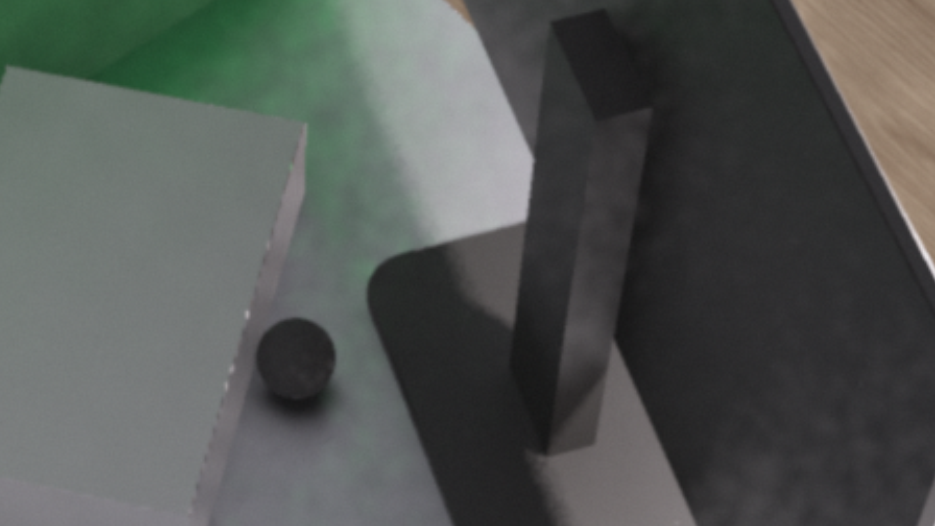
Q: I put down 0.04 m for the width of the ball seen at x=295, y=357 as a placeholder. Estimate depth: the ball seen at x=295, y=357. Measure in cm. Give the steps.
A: Actual span: about 3.8 cm
Endpoints: (268, 330), (323, 384)
Span in pixels = sqrt((323 - 268)^2 + (384 - 330)^2) = 77 px
Focal length: about 2900 px
Depth = focal length * actual span / span in pixels = 2900 * 3.8 / 77 = 143.1 cm
